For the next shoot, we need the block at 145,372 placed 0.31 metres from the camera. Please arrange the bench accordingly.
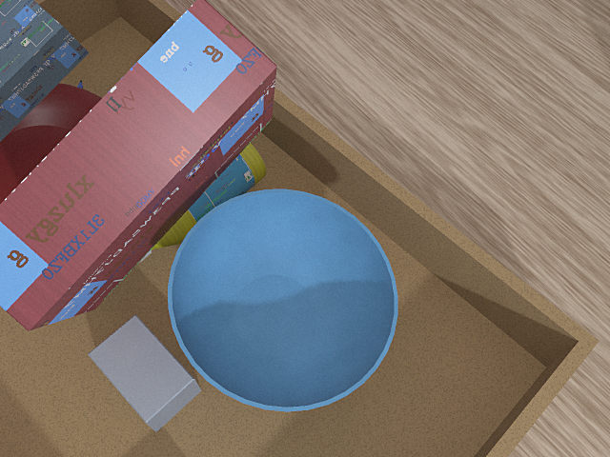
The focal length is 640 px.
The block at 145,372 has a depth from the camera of 0.5 metres.
